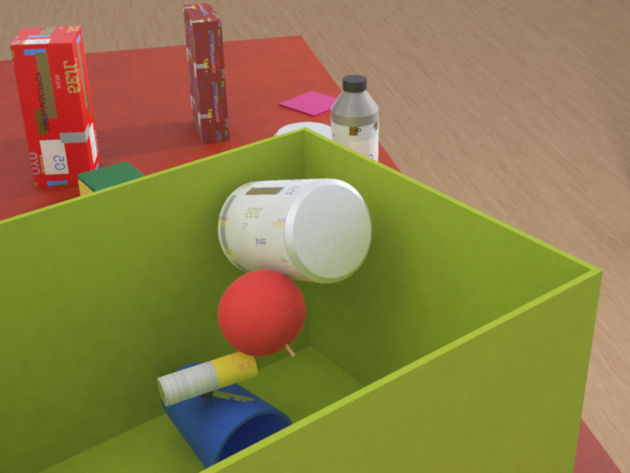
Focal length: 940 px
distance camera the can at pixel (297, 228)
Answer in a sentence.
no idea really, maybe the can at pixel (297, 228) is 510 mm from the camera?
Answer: Along the camera's viewing axis, the can at pixel (297, 228) is 645 mm out.
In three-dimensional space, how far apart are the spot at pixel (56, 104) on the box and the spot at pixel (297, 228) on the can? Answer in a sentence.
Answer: Measured in 3D, the distance from the spot at pixel (56, 104) on the box to the spot at pixel (297, 228) on the can is 608 mm.
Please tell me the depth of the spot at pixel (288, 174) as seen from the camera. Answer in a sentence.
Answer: The camera is separated from the spot at pixel (288, 174) by 782 mm.
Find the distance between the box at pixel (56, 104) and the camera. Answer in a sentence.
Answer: In camera coordinates, the box at pixel (56, 104) has a depth of 1148 mm.
